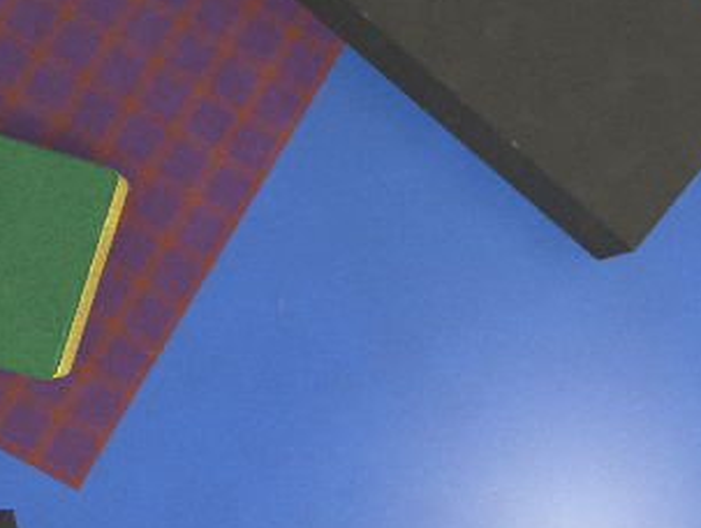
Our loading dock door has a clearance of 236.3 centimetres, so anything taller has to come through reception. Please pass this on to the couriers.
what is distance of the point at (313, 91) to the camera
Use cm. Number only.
40.1
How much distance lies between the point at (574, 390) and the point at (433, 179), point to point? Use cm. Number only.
9.1
